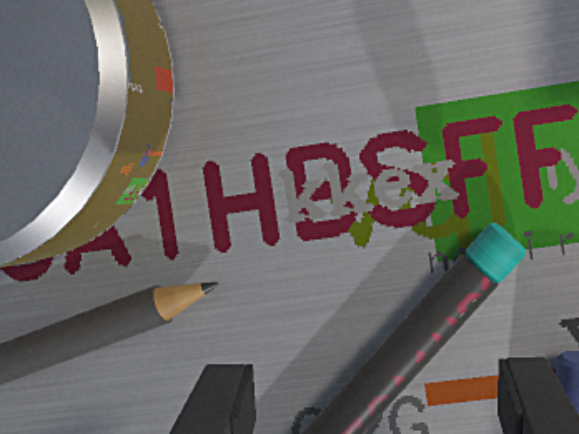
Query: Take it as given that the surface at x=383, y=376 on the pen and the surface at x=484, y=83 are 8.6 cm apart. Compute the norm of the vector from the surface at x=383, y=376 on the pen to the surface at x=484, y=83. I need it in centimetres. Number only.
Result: 8.6
